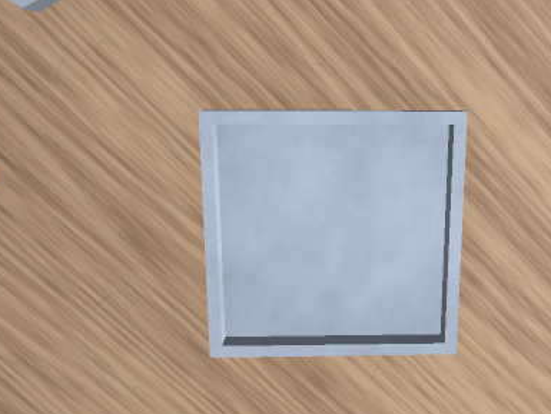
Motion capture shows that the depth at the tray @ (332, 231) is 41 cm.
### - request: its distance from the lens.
41 cm

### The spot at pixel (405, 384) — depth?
43.3 cm

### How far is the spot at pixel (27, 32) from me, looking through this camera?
40.3 cm

